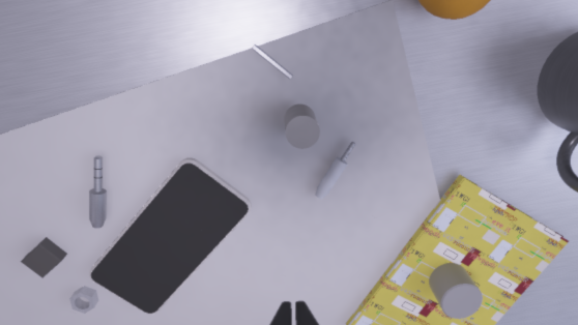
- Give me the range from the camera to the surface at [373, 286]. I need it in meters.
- 0.407 m
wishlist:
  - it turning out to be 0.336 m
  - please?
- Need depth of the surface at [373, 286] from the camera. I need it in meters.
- 0.407 m
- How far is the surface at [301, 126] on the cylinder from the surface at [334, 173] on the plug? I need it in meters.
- 0.061 m
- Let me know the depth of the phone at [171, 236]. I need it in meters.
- 0.371 m
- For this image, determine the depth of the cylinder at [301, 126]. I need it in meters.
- 0.312 m
